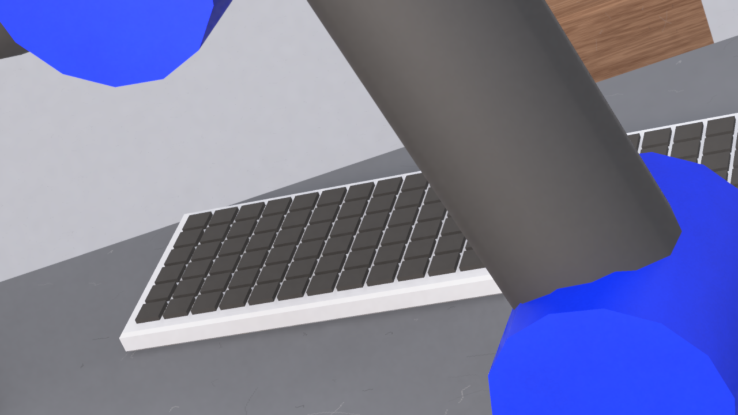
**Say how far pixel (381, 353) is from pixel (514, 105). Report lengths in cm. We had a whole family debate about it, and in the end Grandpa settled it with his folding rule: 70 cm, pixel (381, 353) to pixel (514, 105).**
70 cm

